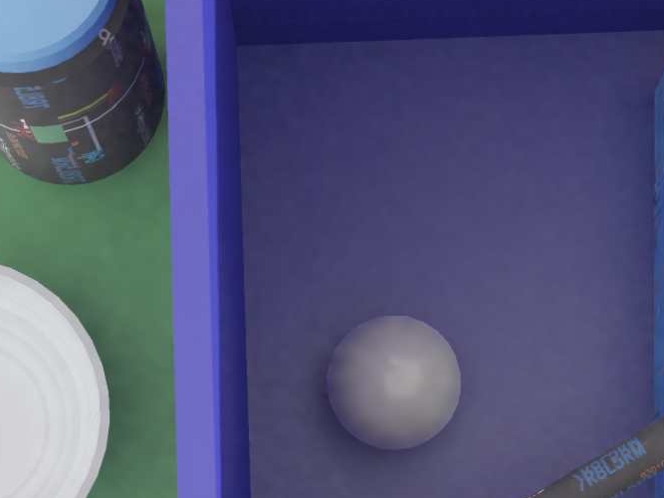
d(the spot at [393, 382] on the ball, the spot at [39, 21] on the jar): 169 millimeters
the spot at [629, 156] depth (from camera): 850 millimeters
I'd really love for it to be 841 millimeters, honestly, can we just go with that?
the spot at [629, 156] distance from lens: 850 millimeters
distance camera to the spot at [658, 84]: 841 millimeters
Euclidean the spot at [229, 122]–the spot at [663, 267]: 150 millimeters
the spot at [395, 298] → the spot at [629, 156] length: 92 millimeters
